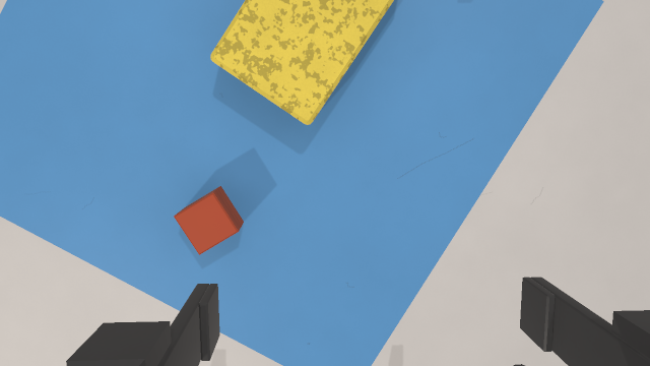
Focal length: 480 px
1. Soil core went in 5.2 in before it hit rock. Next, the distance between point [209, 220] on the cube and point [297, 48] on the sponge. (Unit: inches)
3.6 in
